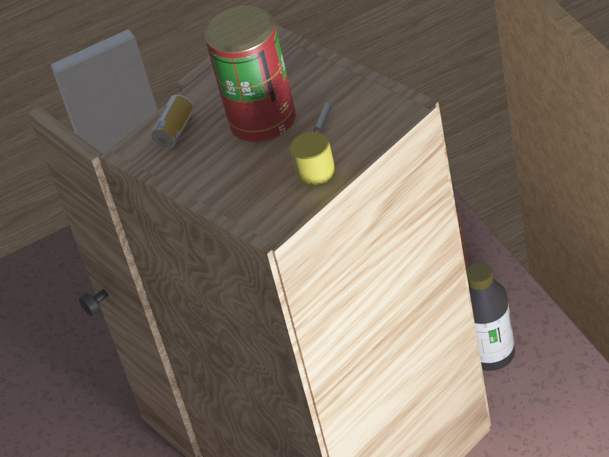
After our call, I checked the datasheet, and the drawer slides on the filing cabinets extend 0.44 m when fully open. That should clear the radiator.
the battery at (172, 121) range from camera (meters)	1.79
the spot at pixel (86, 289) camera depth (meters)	2.4
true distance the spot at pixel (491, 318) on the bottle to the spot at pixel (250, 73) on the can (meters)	0.54
